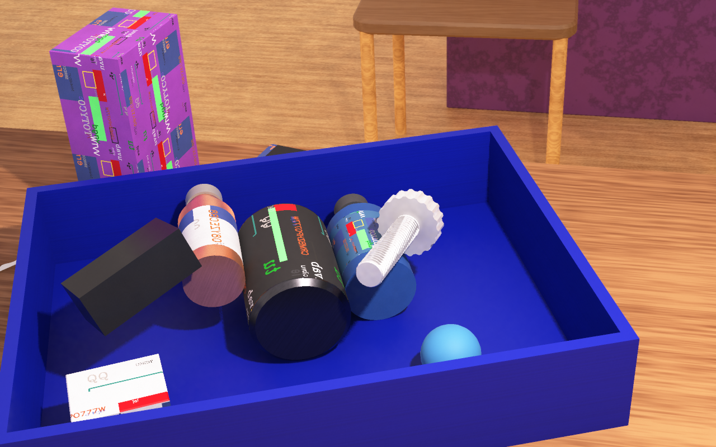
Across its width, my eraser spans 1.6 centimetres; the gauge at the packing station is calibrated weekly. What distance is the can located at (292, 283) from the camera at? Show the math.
Actual span ≈ 7.1 cm
Opposite edges: (243, 295), (338, 268)
Span in the image = √((338 - 243)² + (295 - 268)²) = 99 px
Focal length ≈ 1040 px
Depth = focal length × actual span / span in the image = 1040 × 7.1 / 99 = 74.6 cm
